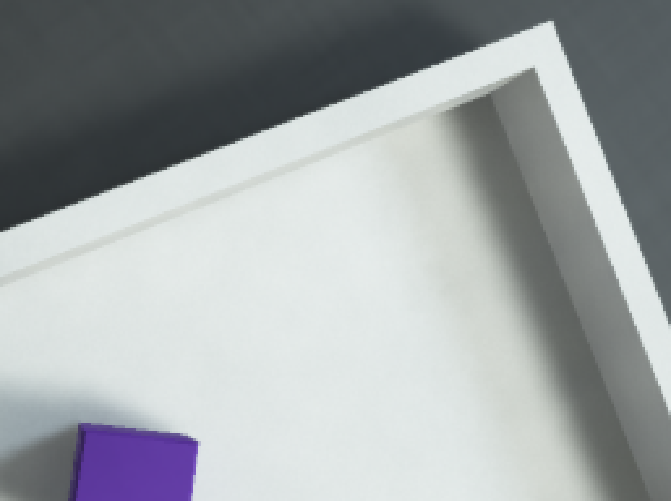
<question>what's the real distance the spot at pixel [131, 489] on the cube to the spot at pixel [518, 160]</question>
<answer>about 12.2 centimetres</answer>
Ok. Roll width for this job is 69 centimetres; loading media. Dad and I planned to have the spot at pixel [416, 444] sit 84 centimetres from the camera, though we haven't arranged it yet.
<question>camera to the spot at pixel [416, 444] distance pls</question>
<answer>about 25.3 centimetres</answer>
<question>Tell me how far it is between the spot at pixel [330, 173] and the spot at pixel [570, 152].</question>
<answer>about 5.5 centimetres</answer>
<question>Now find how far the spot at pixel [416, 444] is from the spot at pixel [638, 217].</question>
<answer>about 8.3 centimetres</answer>
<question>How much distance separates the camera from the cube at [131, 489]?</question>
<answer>about 21.3 centimetres</answer>
